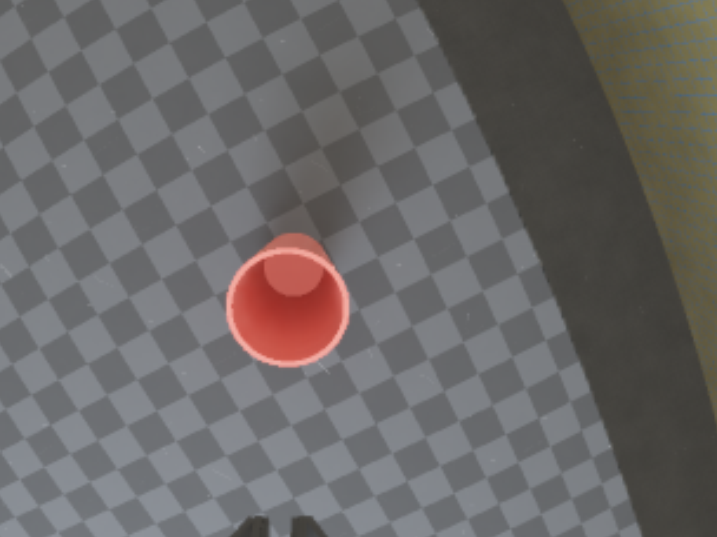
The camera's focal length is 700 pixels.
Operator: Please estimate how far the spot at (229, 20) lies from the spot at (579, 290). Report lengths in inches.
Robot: approximately 34.7 inches
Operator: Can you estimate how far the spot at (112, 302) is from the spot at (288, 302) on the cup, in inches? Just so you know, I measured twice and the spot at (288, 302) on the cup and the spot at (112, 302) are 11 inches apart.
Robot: 11 inches
